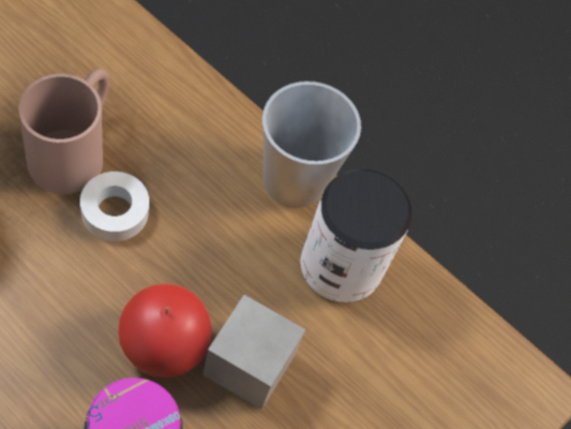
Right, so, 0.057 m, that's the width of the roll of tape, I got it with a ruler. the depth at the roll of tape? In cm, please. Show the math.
Physical size = 5.7 cm, as given
Opposite edges: (80, 206), (148, 206)
Apparent size = 148 − 80 = 68 px
Focal length ≈ 1030 px
Depth = focal length × physical size ÷ apparent size = 1030 × 5.7 ÷ 68 = 86.3 cm
